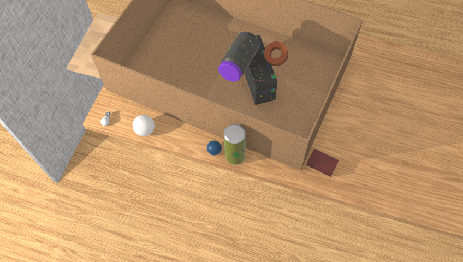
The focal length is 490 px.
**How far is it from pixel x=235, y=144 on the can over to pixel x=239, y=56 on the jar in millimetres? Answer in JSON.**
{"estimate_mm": 230}

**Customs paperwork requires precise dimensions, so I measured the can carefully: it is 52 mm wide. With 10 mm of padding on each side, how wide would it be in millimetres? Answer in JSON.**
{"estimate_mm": 72}

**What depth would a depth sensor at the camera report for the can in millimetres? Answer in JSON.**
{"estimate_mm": 1239}

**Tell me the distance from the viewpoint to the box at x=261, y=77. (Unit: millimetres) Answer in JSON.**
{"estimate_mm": 1364}

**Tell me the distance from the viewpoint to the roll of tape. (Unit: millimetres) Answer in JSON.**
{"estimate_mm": 1370}

